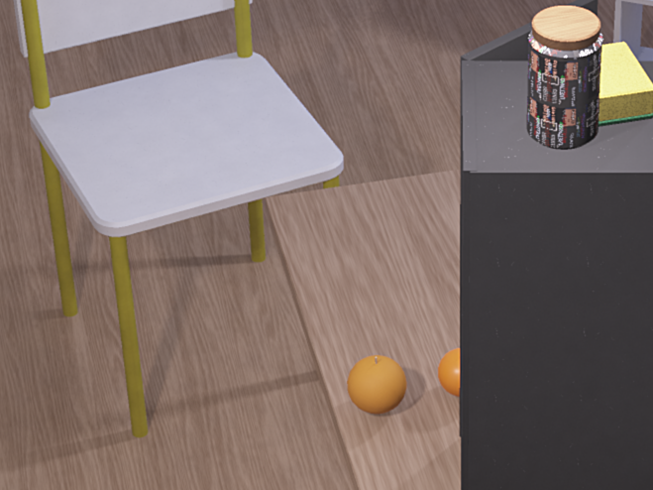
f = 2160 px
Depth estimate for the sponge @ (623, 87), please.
2.37 meters
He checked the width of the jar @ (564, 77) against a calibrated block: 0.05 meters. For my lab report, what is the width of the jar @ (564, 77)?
0.05 meters
